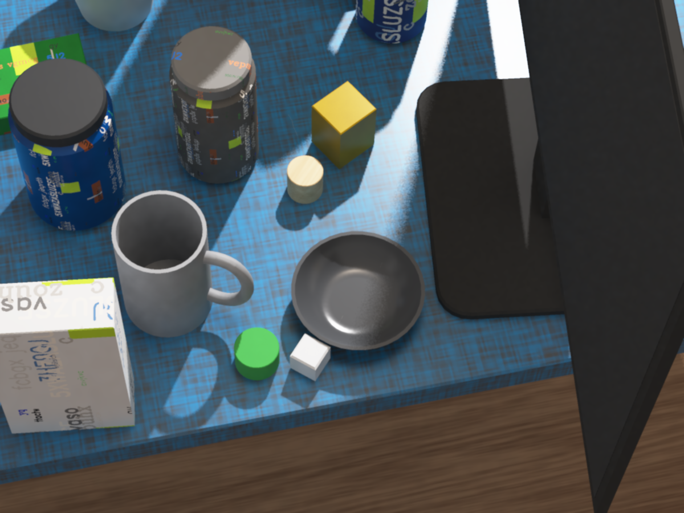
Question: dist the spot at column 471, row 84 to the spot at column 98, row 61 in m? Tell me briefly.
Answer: Roughly 0.31 meters.

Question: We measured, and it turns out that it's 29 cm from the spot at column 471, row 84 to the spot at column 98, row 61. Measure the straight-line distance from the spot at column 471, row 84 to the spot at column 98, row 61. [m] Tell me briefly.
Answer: I get 0.29 meters.

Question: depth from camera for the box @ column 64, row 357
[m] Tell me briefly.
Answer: 1.11 meters from the camera.

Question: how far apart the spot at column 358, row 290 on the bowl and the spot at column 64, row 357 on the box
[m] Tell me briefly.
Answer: Straight line: 0.25 meters.

